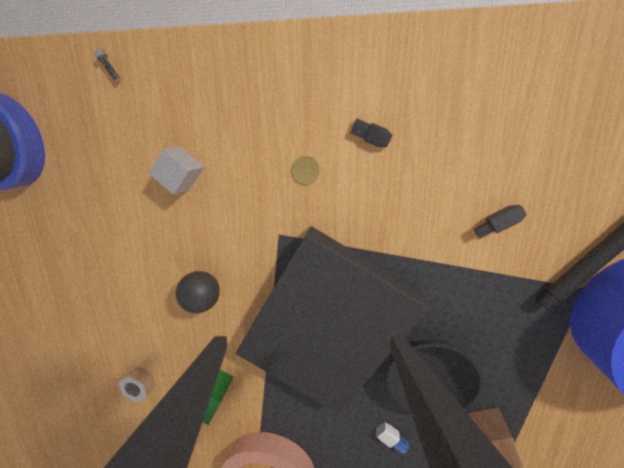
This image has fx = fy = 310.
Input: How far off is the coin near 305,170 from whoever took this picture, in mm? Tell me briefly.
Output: Its depth is about 261 mm.
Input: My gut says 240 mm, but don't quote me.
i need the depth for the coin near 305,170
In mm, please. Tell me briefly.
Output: Depth: 261 mm.
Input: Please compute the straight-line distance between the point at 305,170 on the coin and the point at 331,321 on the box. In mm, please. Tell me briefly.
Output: They're about 132 mm apart.
